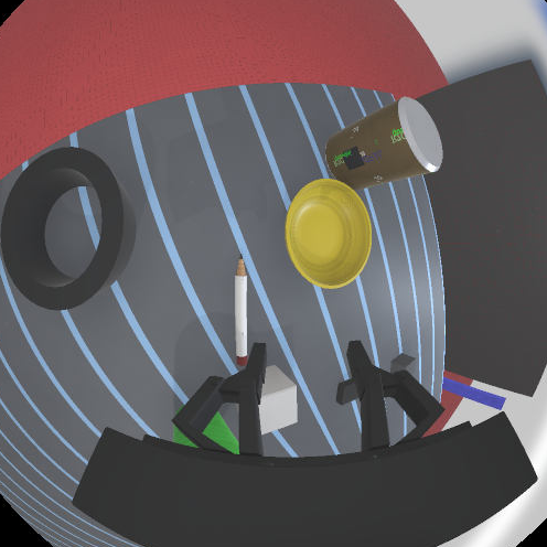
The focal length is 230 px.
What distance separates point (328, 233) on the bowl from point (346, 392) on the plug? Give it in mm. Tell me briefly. They're about 198 mm apart.
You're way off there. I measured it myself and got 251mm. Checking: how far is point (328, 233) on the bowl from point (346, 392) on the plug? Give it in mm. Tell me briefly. 251 mm
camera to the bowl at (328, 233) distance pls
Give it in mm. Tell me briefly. That's 293 mm.
